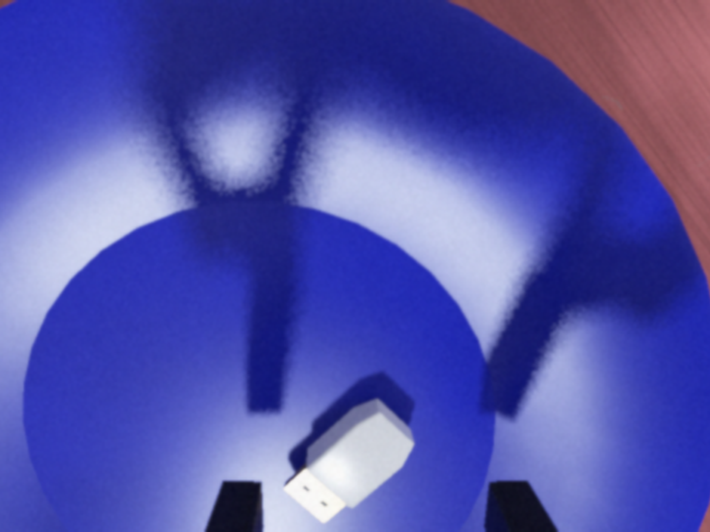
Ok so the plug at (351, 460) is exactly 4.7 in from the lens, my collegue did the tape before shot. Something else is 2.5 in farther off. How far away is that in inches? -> 7.2 in
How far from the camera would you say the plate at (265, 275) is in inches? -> 4.6 in
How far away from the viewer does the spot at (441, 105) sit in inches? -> 3.9 in
